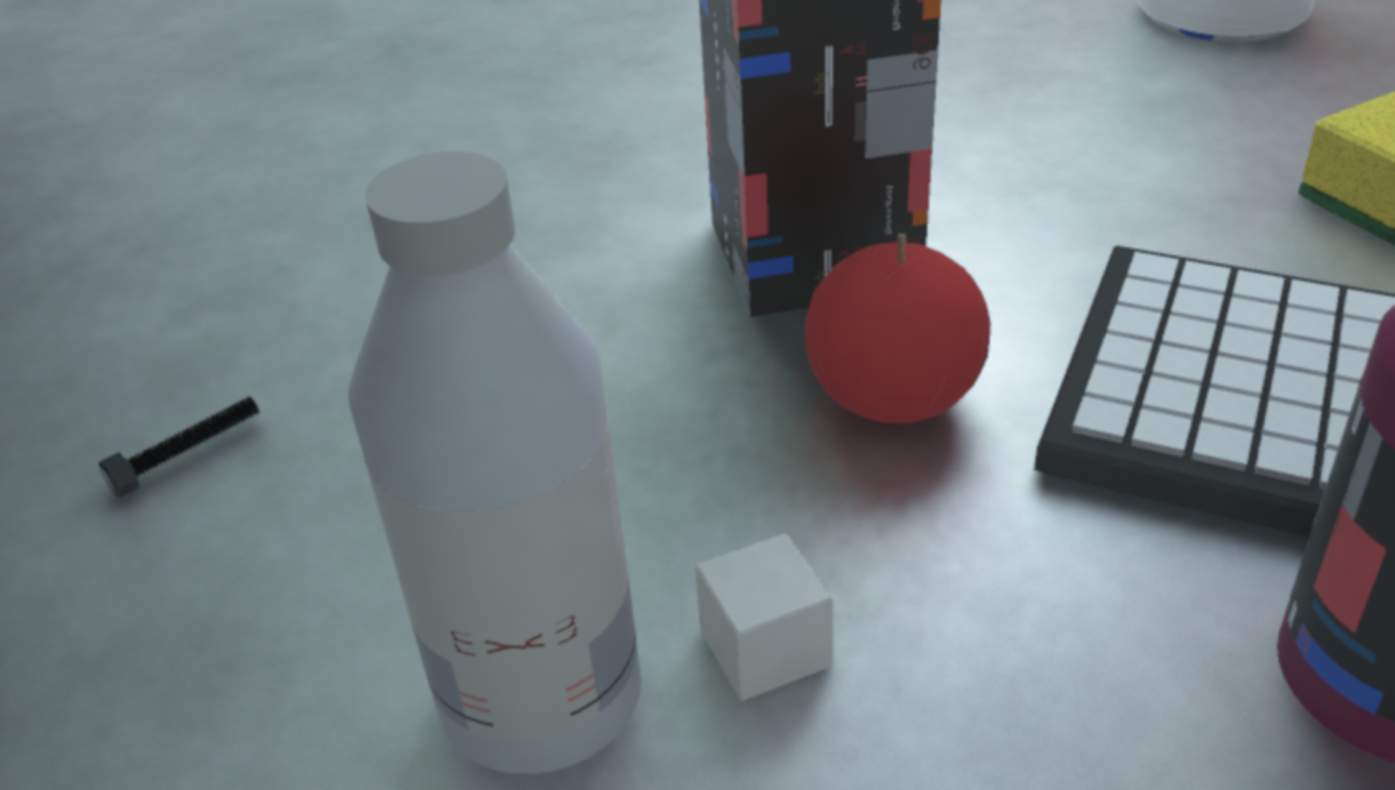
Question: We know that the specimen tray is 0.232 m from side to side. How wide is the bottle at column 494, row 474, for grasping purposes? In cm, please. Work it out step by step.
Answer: Depth ≈ 31.2 cm
Opposite edges: (371, 479), (610, 445)
Size in pixels = √((610 - 371)² + (479 - 445)²) = 241 px
Focal length ≈ 1320 px
Real size = depth × size in pixels / focal length = 31.2 × 241 / 1320 = 5.7 cm
